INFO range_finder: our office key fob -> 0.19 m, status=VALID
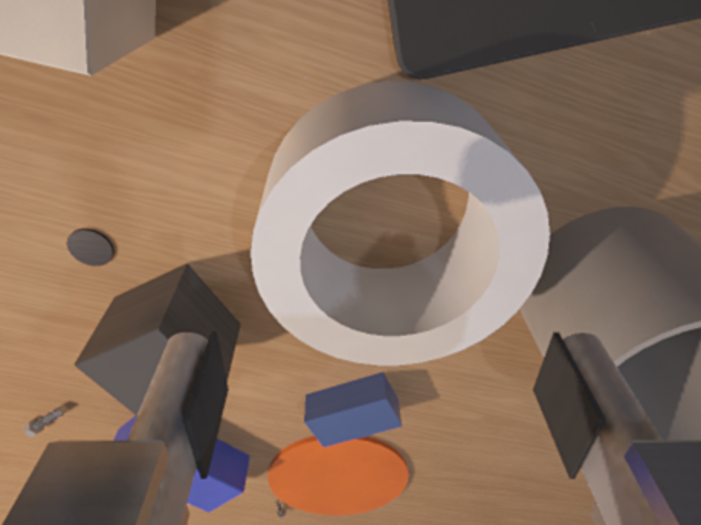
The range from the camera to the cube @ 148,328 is 0.2 m.
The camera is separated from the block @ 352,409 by 0.27 m.
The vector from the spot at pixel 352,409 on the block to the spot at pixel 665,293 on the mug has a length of 0.17 m.
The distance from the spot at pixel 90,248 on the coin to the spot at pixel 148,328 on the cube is 0.06 m.
